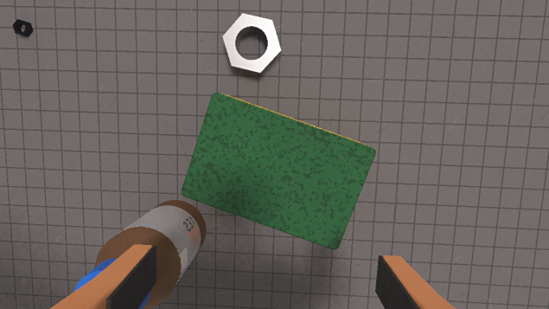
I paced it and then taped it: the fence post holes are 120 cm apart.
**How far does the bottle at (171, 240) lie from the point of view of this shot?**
19 cm.

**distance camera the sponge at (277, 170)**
20.2 cm.

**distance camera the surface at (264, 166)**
20.2 cm.

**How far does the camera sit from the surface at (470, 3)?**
21.9 cm.

